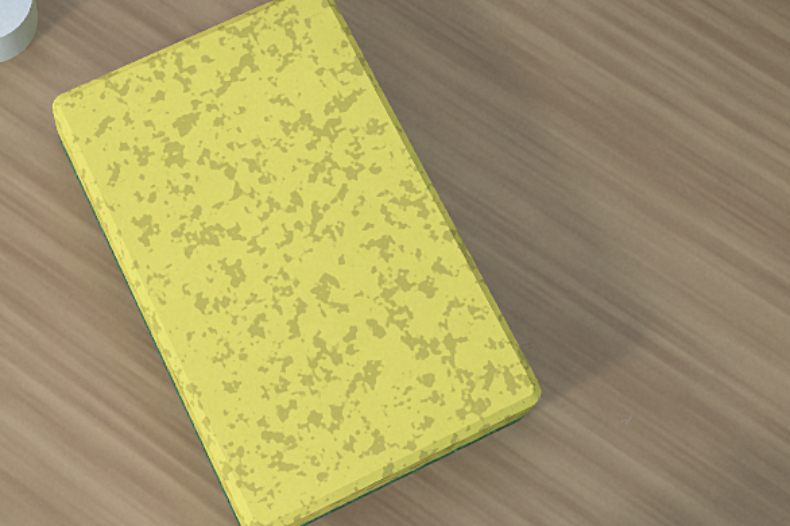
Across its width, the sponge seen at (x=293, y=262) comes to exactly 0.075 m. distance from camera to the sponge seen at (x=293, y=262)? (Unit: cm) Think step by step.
Physical size = 7.5 cm (given)
Endpoints: (146, 327), (433, 187)
Size in the image = sqrt((433 - 146)**2 + (327 - 187)**2) = 319 px
Focal length ~ 1920 px
Depth = focal length * physical size / size in the image = 1920 * 7.5 / 319 = 45.1 cm
